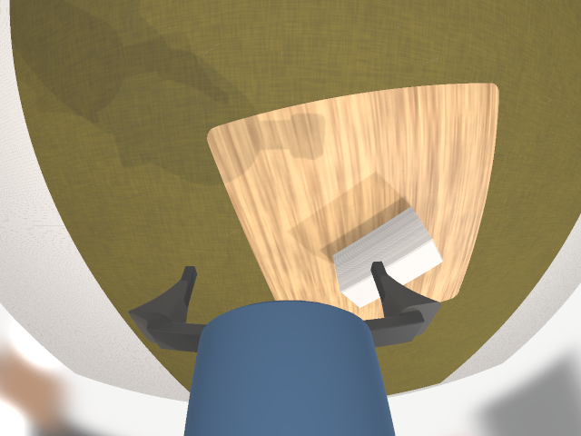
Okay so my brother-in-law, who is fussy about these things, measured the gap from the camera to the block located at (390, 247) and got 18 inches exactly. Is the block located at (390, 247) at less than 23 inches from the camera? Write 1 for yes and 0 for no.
1

